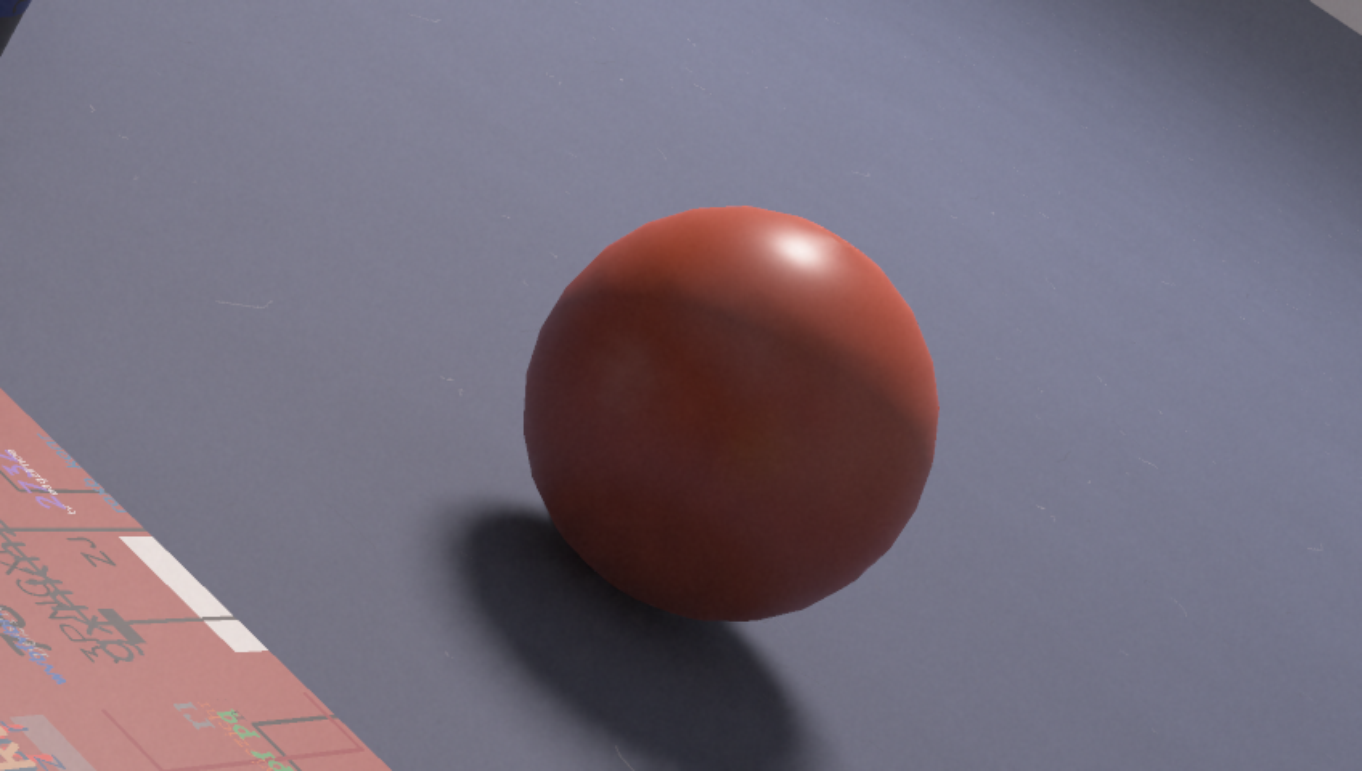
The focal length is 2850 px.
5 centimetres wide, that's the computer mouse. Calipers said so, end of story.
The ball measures 6 centimetres across.
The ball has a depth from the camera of 36 centimetres.
